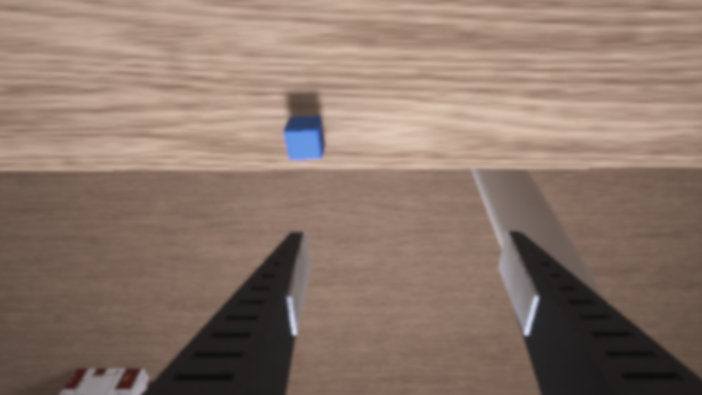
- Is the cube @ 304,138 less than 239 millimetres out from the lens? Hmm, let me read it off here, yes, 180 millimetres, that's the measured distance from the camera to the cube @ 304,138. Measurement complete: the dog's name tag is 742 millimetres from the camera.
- Yep.
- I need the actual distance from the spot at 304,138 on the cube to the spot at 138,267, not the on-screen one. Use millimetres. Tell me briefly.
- Straight line: 908 millimetres.
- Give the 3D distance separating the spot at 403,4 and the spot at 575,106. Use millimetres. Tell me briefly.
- Straight line: 96 millimetres.
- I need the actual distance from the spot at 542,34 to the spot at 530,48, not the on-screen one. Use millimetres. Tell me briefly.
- It comes to 7 millimetres.
